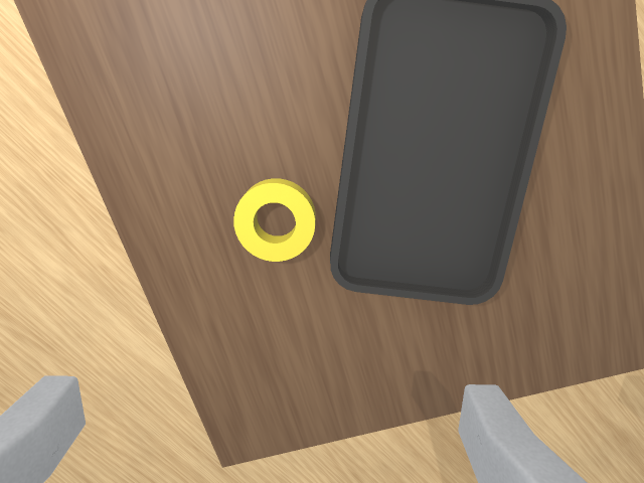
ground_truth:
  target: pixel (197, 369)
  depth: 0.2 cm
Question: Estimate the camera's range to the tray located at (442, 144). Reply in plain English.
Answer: Its depth is about 34.8 cm.

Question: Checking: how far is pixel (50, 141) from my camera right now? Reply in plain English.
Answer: Its depth is about 35.5 cm.

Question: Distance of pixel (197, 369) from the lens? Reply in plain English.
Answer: It looks closer to 41.3 cm, so I'd double-check that 0.2 cm.

